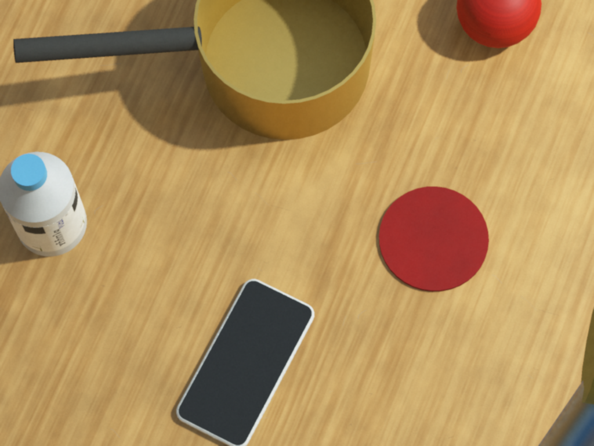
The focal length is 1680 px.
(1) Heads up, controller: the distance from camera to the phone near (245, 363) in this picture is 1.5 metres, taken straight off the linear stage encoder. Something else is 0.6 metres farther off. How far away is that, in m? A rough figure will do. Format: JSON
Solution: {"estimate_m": 2.1}
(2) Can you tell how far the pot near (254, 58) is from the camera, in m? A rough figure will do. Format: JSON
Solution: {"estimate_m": 1.6}
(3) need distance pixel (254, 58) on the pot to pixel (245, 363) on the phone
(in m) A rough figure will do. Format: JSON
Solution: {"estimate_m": 0.3}
